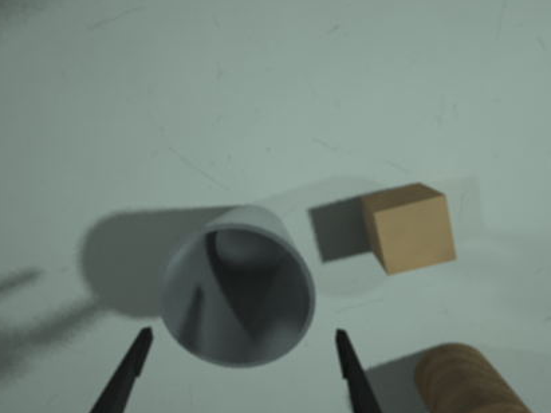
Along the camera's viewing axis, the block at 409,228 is 22.4 centimetres out.
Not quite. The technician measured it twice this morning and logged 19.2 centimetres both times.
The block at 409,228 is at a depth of 19.2 centimetres.
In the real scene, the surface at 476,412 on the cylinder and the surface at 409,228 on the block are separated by 10.9 centimetres, point to point.
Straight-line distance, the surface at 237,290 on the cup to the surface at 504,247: 17.4 centimetres.
